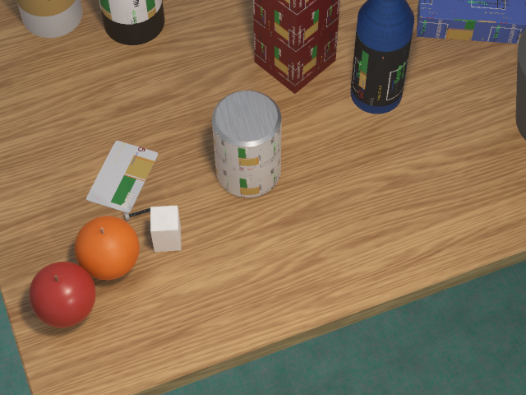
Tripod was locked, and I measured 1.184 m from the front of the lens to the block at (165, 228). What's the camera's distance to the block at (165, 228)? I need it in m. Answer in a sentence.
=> I'll go with the given 1.184 m.
